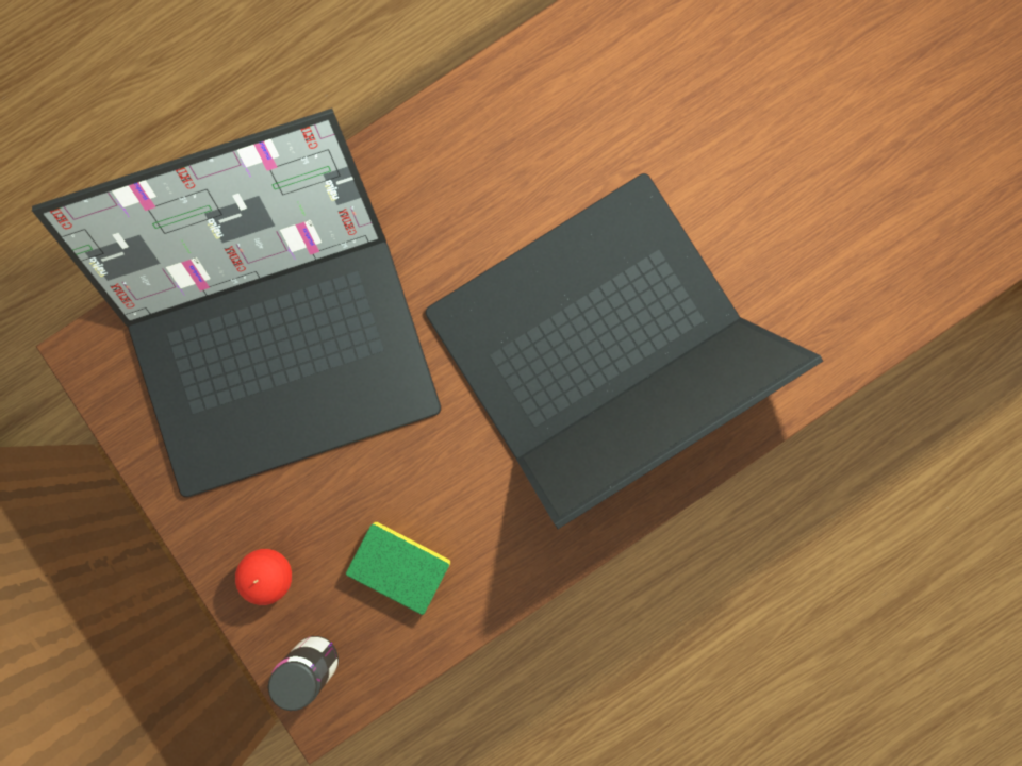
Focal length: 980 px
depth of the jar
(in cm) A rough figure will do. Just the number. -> 113
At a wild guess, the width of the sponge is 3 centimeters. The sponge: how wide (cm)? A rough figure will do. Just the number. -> 8
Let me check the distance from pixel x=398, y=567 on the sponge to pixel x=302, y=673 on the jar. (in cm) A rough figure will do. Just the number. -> 18
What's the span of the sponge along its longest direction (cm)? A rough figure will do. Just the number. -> 11
